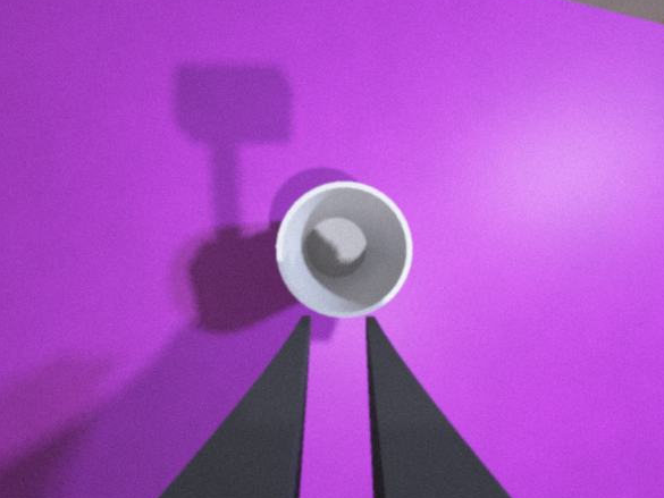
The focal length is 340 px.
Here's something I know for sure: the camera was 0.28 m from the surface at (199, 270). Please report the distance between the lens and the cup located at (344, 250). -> 0.281 m
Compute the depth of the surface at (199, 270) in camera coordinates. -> 0.28 m
